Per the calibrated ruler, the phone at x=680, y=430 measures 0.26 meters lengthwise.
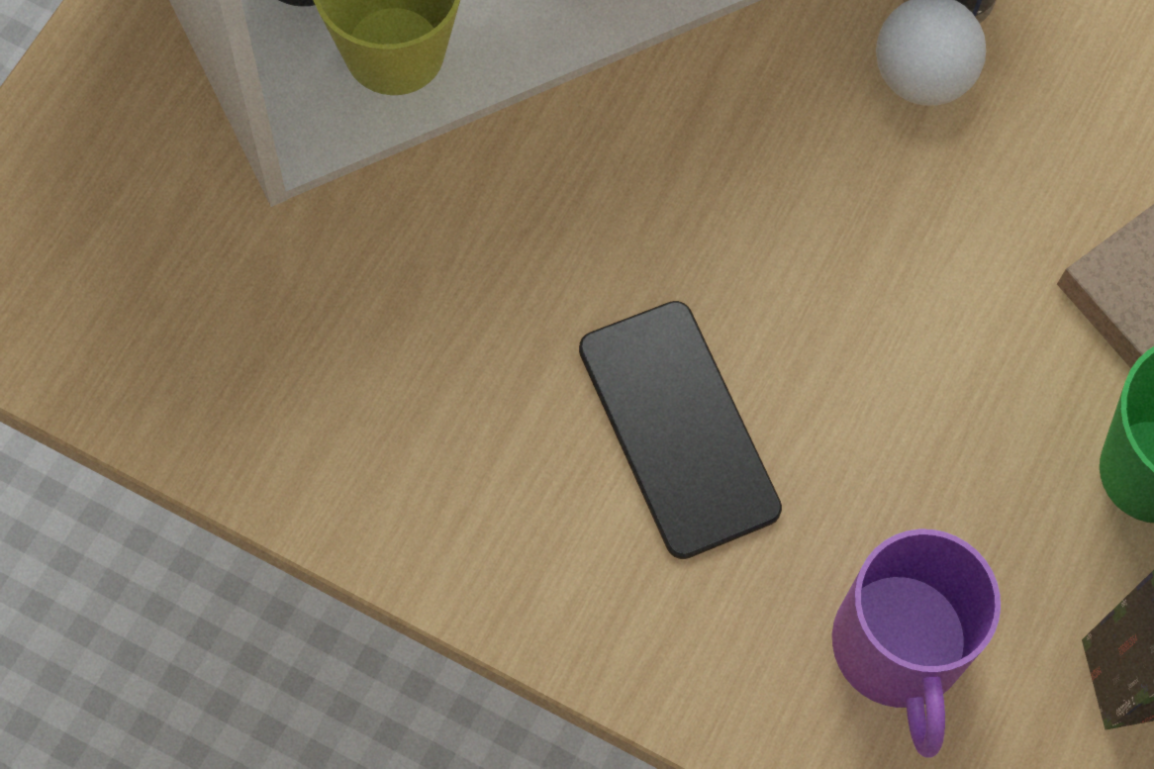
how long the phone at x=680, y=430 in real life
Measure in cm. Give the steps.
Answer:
Real span = 26.0 cm (as stated)
There's nothing to calculate: the length is 26.0 cm.
